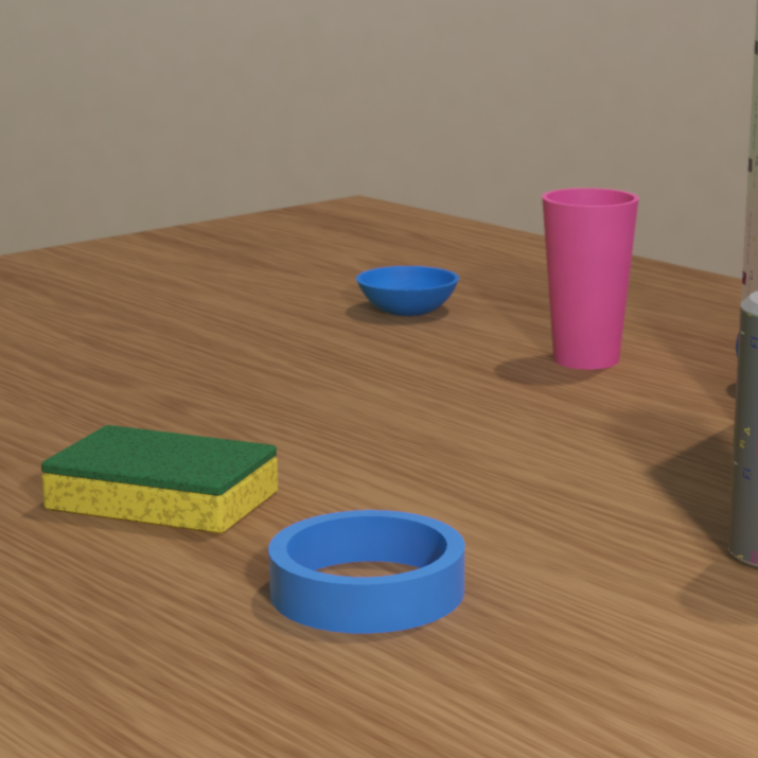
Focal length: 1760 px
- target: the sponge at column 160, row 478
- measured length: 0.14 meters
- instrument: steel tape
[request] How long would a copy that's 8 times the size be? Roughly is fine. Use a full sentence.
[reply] That would be 1.12 meters.
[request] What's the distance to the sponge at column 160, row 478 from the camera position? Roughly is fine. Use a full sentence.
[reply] The range from the camera to the sponge at column 160, row 478 is 1.04 meters.
